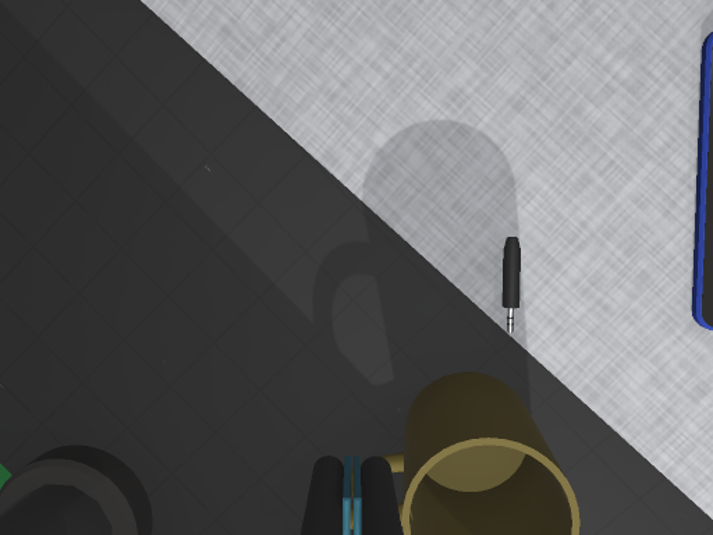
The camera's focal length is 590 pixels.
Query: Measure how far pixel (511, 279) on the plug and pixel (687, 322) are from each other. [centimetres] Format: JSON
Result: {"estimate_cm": 9.7}
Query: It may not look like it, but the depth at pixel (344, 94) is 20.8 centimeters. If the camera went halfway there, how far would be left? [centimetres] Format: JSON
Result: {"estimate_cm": 10.4}
